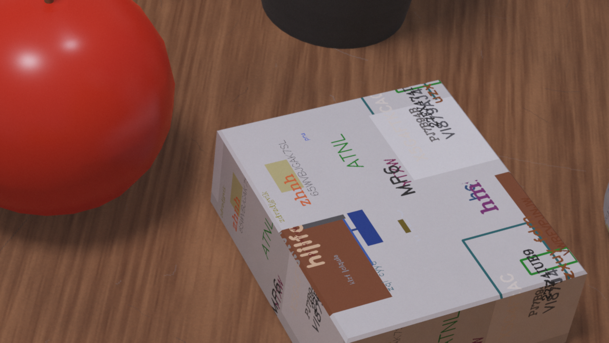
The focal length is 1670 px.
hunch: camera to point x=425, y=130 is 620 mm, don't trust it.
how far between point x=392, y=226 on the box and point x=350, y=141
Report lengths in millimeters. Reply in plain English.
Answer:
About 34 mm.
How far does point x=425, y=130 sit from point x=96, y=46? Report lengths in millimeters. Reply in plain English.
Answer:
Estimated: 97 mm.
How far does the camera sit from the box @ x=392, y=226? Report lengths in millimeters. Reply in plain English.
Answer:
Estimated at 439 mm.
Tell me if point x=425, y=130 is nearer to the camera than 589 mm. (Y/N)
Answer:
Y
